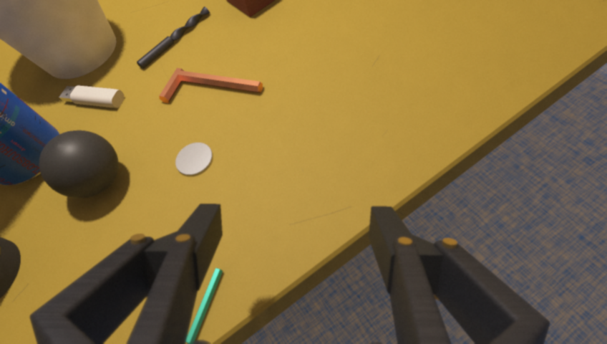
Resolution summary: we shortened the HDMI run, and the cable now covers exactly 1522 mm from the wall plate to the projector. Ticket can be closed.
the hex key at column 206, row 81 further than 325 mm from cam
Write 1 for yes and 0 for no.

0

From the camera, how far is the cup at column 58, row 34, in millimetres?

271 mm.

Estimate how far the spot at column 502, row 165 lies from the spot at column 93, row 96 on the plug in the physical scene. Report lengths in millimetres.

1030 mm.

